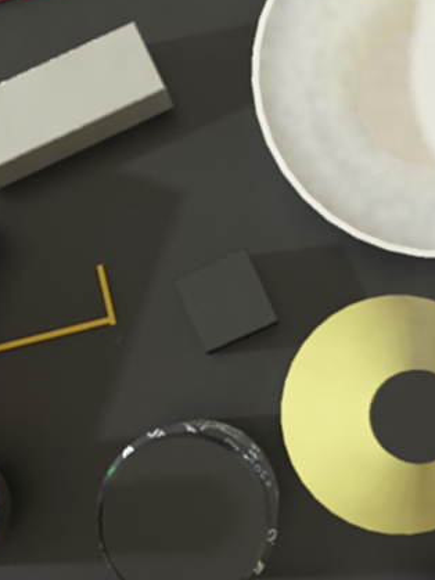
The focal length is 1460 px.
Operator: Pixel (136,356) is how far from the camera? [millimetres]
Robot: 789mm
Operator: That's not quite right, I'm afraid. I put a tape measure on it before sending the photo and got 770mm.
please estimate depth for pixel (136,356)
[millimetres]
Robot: 770mm
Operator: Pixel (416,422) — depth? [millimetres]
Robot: 460mm
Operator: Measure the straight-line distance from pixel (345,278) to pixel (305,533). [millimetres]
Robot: 132mm
